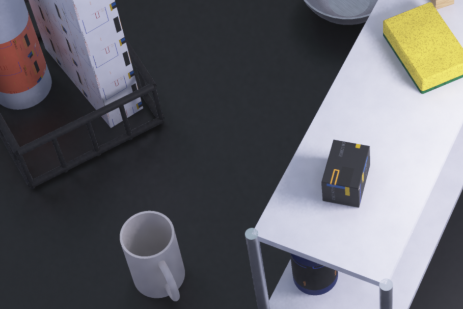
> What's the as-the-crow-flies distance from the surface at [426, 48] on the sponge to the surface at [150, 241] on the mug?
0.45m
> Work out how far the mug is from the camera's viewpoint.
1.73m
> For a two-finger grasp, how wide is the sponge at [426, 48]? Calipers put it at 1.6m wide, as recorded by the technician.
About 0.08m, going by the photo. Is 1.6m a typo?
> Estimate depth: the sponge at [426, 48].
1.63m
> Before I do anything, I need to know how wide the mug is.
0.07m
